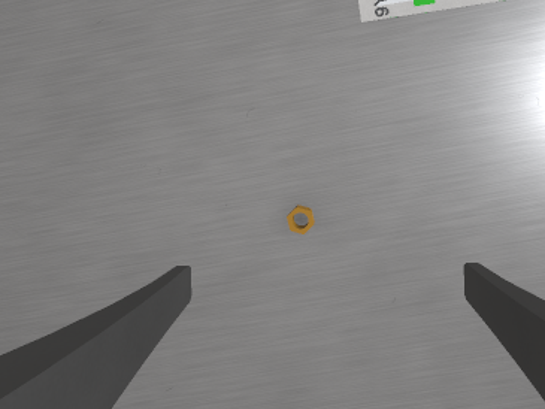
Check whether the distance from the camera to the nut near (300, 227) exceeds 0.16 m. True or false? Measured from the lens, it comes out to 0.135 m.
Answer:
false
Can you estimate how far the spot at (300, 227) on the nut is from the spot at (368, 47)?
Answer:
0.077 m
